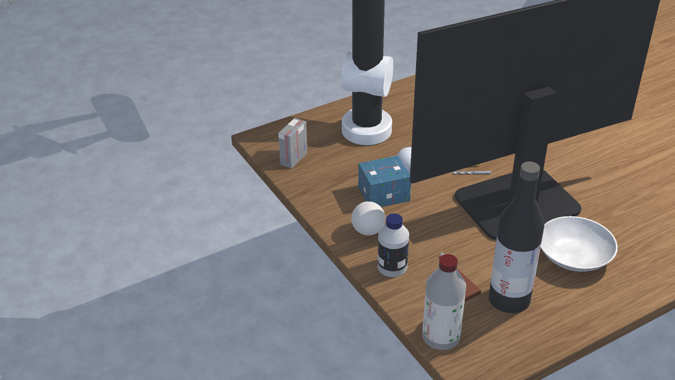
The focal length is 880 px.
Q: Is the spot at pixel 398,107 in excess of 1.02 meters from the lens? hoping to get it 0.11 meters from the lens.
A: yes
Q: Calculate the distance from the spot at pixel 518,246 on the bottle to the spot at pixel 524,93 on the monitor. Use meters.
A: 0.32
